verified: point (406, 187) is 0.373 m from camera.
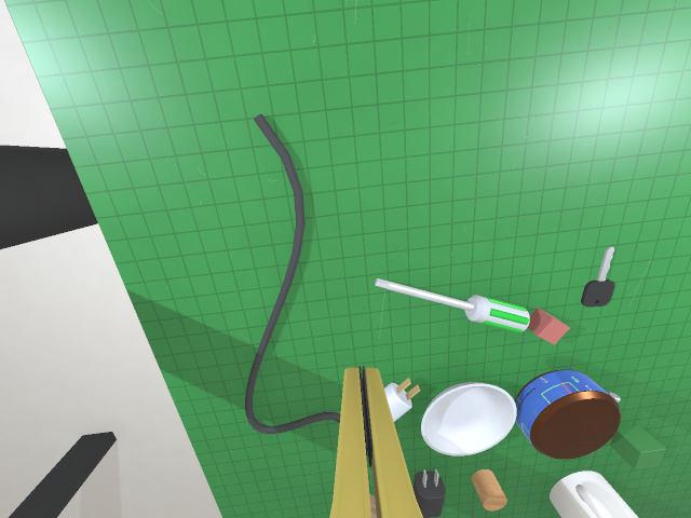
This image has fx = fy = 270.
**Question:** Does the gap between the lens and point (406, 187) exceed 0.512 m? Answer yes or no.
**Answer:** No

